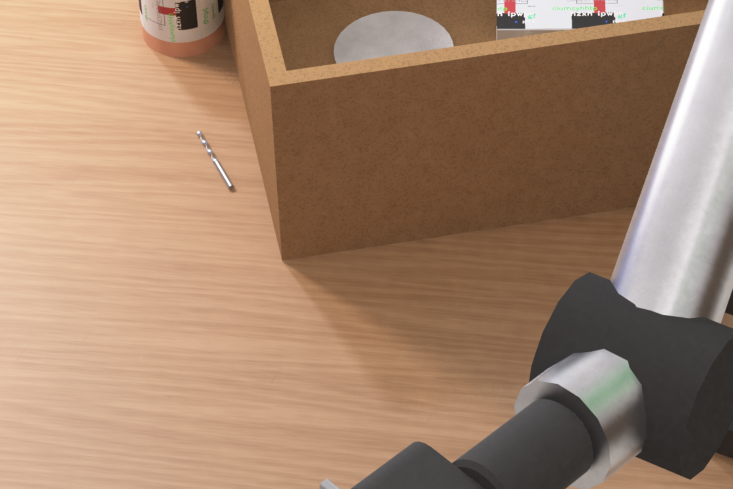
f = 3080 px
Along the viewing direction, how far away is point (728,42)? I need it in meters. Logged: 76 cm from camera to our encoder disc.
It's 1.75 meters away.

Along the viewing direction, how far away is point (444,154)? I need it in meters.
2.21 meters.

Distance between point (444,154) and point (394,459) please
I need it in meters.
roughly 0.6 meters

